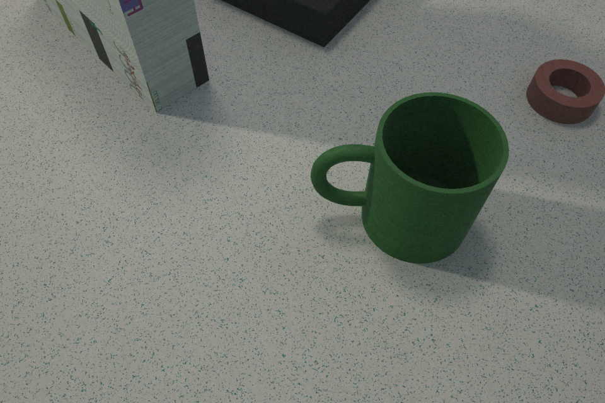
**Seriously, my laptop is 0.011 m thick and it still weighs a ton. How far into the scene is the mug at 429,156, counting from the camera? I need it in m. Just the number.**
0.354

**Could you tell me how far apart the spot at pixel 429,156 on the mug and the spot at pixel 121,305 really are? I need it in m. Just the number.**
0.226

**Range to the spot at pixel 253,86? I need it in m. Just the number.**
0.426

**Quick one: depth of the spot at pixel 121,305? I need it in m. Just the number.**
0.321

